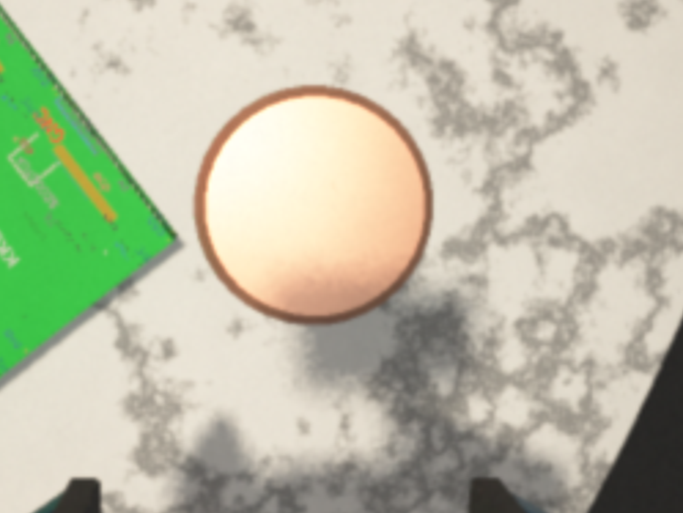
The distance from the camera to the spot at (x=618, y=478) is 44.8 in.
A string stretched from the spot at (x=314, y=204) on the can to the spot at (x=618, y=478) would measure 40.5 in.
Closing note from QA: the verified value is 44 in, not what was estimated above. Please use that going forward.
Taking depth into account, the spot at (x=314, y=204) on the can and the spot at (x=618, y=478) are 44 in apart.
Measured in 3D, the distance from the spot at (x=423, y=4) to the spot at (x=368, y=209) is 6.2 in.
